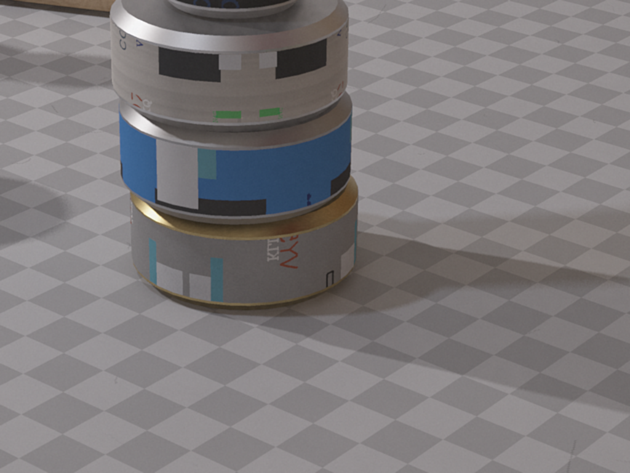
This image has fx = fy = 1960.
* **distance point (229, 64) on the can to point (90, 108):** 232mm
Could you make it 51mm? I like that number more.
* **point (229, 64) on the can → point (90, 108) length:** 232mm
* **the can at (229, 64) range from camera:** 664mm
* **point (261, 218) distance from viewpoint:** 690mm
